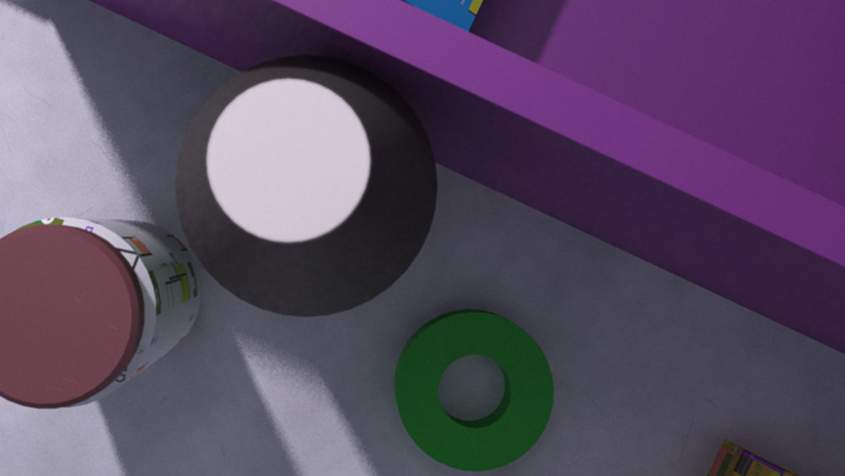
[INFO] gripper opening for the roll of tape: 0.07 m.
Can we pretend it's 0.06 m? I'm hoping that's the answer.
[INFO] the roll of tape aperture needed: 0.07 m.
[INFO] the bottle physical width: 0.07 m.
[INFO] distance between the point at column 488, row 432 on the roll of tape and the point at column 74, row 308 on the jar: 0.21 m.
